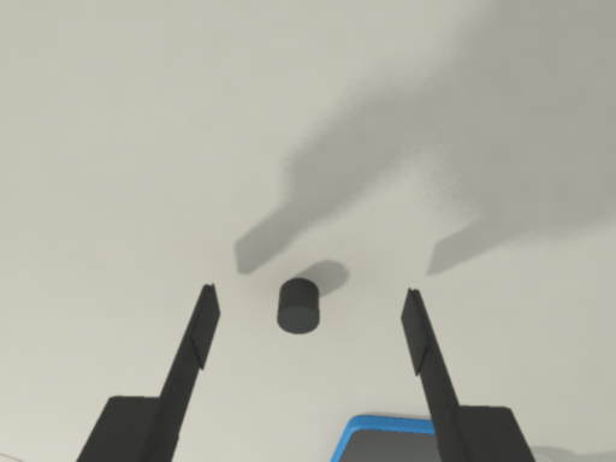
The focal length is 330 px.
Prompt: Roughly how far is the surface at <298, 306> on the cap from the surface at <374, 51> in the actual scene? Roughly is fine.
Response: Approximately 0.09 metres

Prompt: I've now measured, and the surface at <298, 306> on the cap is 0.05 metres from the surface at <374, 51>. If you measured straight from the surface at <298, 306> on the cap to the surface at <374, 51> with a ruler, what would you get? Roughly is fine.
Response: 0.05 metres

